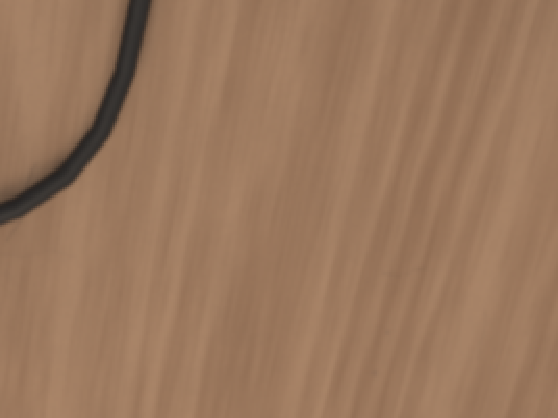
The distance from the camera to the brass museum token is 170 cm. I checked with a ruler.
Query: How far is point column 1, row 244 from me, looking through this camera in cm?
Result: 22.7
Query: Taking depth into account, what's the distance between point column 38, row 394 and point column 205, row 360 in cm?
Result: 3.1
